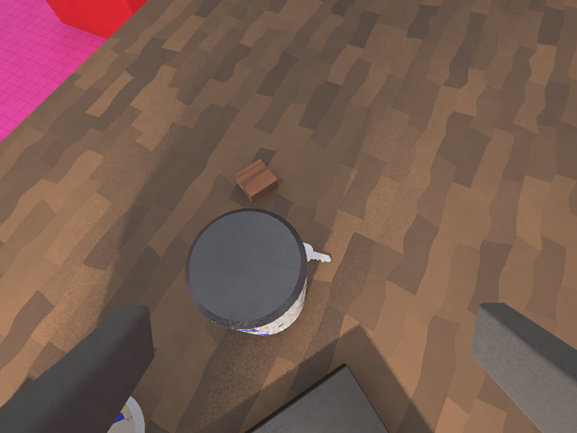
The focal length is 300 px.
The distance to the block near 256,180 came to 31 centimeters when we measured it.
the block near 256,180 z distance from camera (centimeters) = 31
